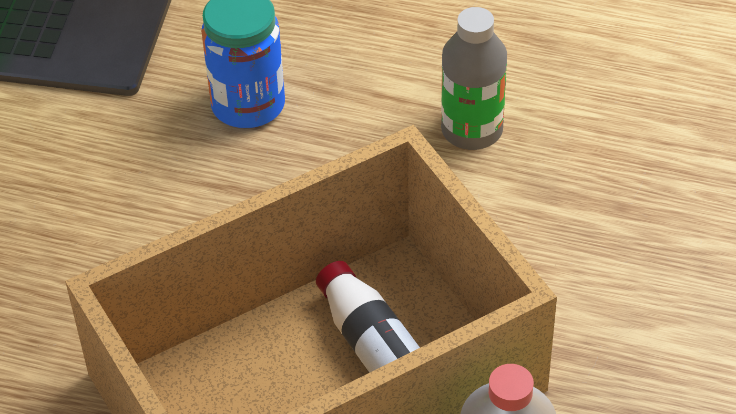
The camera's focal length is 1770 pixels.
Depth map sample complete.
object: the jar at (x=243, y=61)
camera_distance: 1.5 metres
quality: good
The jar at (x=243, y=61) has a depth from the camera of 1.5 metres.
